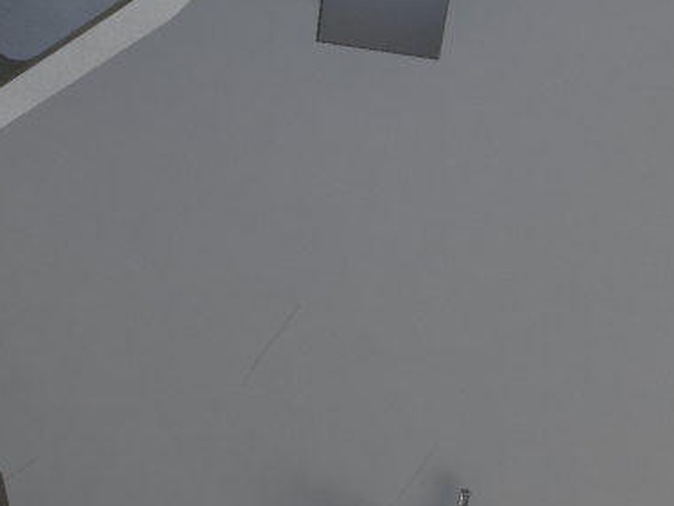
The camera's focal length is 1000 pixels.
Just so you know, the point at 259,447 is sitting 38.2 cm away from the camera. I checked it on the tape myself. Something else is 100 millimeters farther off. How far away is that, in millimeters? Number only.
482
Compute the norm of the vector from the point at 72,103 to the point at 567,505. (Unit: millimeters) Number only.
233
